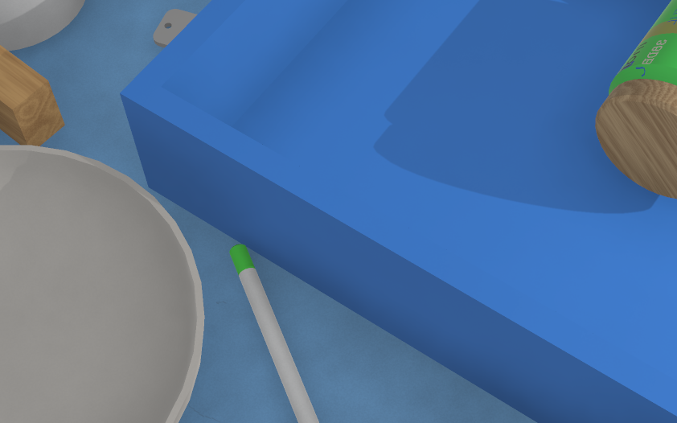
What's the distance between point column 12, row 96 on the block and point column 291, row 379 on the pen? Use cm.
20 centimeters or so.

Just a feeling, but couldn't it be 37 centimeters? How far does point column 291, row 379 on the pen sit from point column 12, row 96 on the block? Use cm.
The distance is about 20 centimeters.

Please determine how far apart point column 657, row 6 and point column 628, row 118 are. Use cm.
Around 12 centimeters, point to point.

